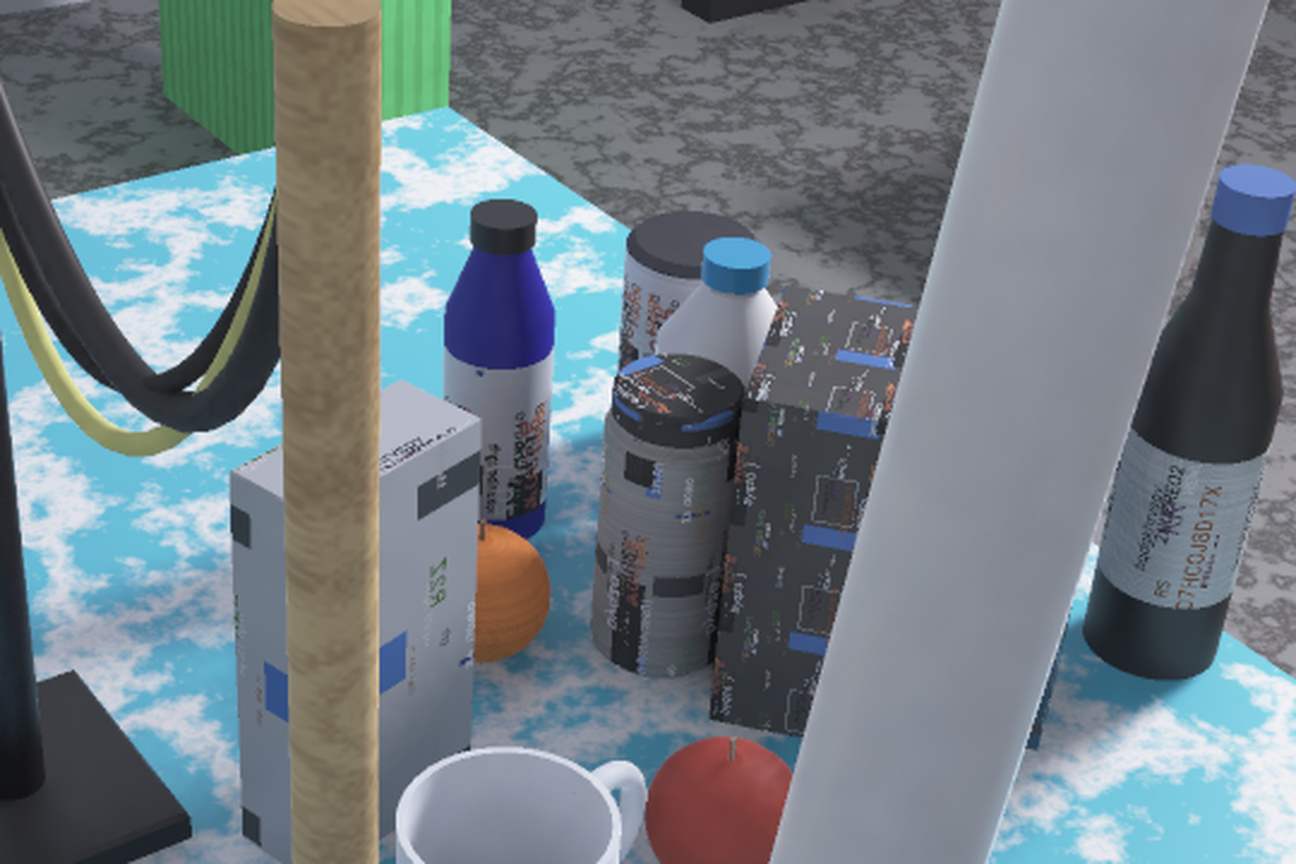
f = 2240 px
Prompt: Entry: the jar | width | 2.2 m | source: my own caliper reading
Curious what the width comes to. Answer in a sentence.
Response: Roughly 2.2 inches. The 2.2 m figure must have the wrong number or unit.

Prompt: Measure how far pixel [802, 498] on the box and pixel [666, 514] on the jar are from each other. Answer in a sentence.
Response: It's about 2.6 inches.

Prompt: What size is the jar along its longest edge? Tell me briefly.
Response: Roughly 5.6 inches.

